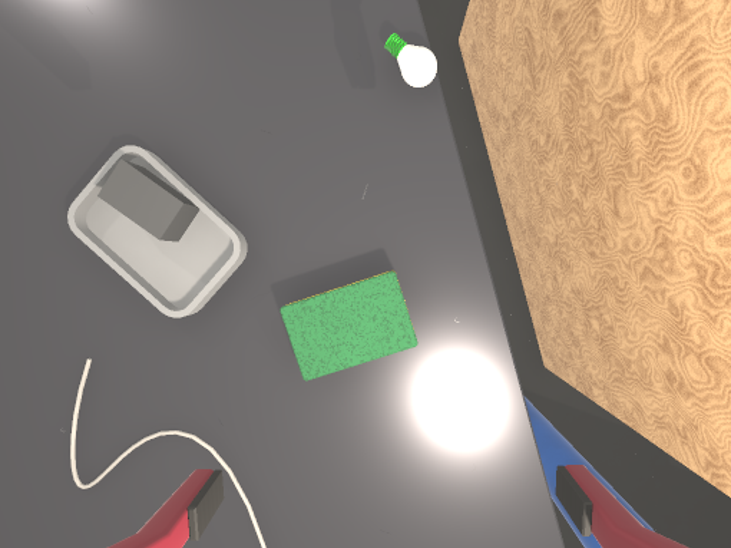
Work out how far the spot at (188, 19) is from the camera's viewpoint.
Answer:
37 cm from the camera.
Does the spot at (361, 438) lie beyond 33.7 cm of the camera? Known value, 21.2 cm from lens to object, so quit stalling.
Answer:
No
